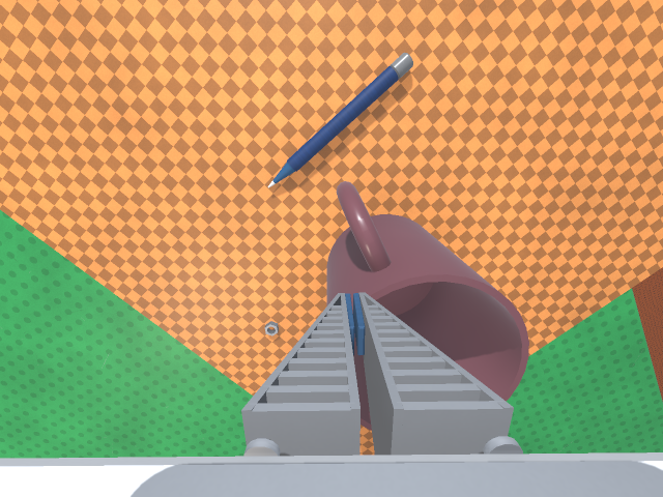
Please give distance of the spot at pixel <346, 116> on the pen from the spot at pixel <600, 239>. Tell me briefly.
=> Roughly 8.2 inches.
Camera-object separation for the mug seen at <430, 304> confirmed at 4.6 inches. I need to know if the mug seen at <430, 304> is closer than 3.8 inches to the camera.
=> Nope
